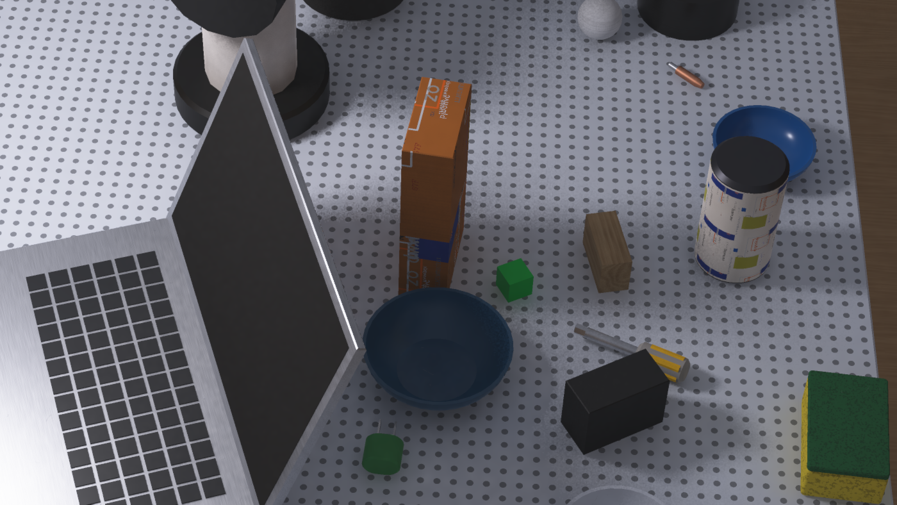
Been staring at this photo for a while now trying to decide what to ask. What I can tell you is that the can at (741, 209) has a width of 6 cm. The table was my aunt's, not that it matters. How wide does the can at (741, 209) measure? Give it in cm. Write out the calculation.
Real size = 6.0 cm (given)
No estimate is needed, so the answer is 6.0 cm.
